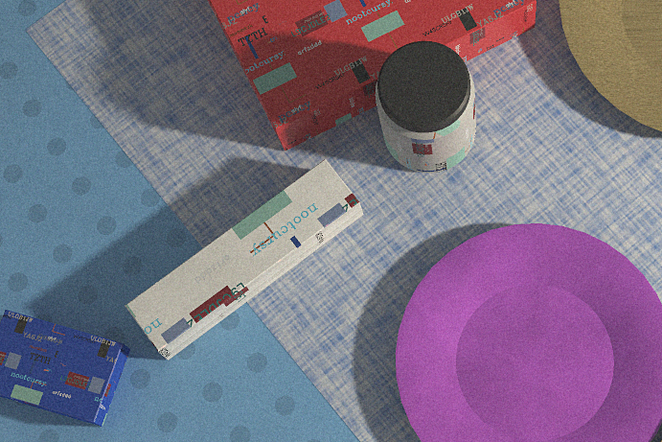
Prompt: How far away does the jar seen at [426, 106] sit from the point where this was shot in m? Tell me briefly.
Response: Looks like 1.056 metres.

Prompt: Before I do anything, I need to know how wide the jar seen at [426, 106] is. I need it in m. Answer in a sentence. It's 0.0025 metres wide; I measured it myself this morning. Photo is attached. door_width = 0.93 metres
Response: I think there's been a mix-up: it looks like 0.072 metres, not 0.0025 metres.

